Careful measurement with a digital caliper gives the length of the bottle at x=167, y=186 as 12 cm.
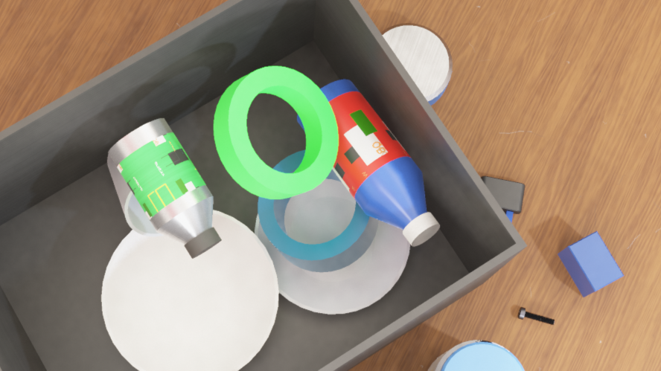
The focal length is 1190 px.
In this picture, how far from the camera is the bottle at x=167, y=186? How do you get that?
Actual size ≈ 12.0 cm (from the question)
Edges: (133, 130), (206, 250)
Size in the image = √((206 − 133)² + (250 − 130)²) = 140 px
Depth = focal length × actual size ÷ size in the image = 1190 × 12.0 ÷ 140 = 102.0 cm
